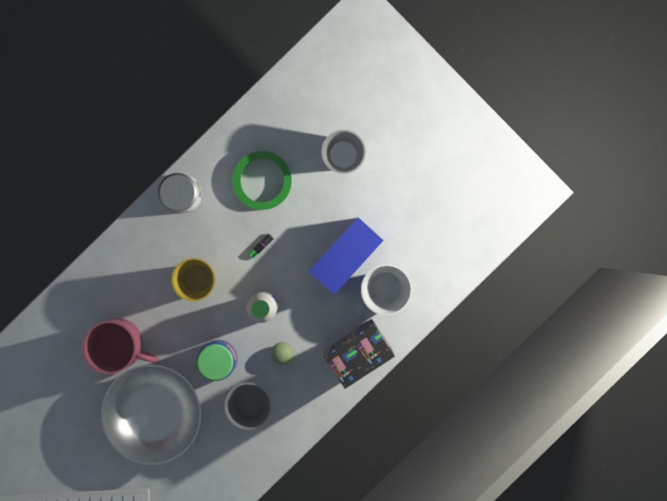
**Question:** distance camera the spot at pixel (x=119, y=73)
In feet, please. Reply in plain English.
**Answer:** It's 12.5 feet away.

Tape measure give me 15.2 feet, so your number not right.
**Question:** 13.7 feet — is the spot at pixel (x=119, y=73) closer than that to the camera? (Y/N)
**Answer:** N

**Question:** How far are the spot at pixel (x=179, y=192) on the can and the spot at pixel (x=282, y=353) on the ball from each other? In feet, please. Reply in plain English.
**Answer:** It comes to 1.3 feet.

